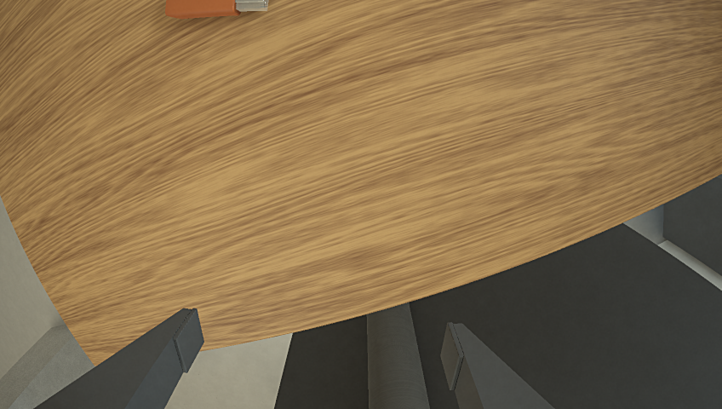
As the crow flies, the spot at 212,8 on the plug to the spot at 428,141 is 5.1 inches.
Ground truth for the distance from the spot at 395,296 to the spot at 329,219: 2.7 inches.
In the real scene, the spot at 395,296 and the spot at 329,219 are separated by 2.7 inches, point to point.
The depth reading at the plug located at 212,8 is 6.5 inches.
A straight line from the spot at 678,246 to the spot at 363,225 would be 67.9 inches long.
